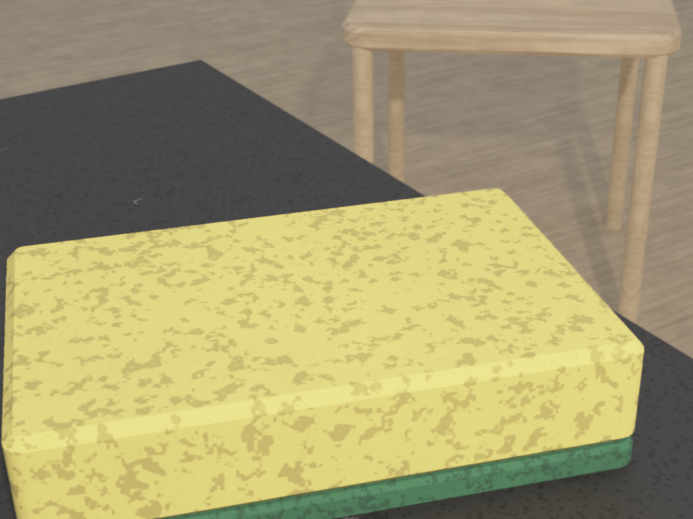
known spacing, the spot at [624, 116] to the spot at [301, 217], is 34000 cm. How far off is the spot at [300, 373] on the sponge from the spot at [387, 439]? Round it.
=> 2 cm.
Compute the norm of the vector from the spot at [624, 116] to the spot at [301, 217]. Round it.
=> I think there's been a mix-up: it looks like 172 cm, not 34000 cm.
